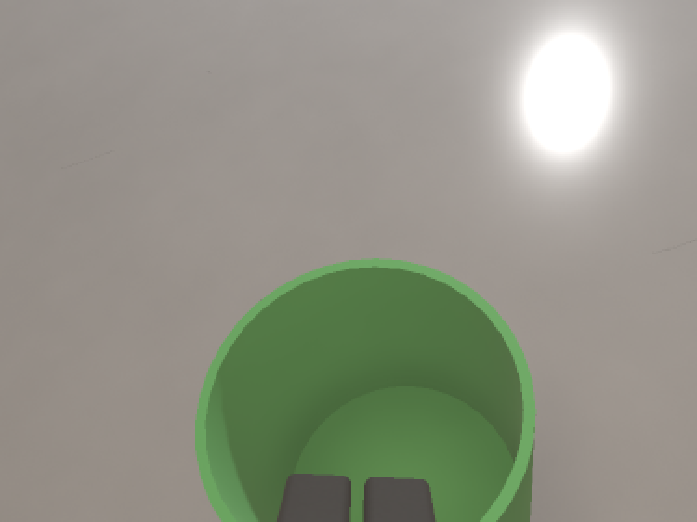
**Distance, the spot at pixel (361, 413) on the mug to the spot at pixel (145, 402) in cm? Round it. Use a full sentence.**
As the crow flies, the spot at pixel (361, 413) on the mug to the spot at pixel (145, 402) is 10 centimetres.

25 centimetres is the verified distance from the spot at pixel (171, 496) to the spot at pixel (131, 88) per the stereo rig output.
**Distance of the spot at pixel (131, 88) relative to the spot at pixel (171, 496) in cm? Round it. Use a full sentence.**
Going straight from the spot at pixel (171, 496) to the spot at pixel (131, 88) covers 25 centimetres.

